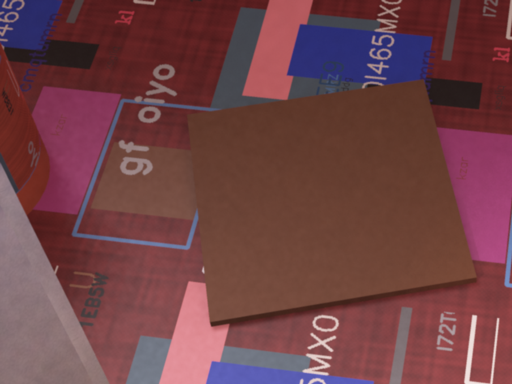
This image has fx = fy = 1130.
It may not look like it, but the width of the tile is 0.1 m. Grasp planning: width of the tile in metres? 0.1 m wide.
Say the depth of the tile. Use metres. That's 0.445 m.
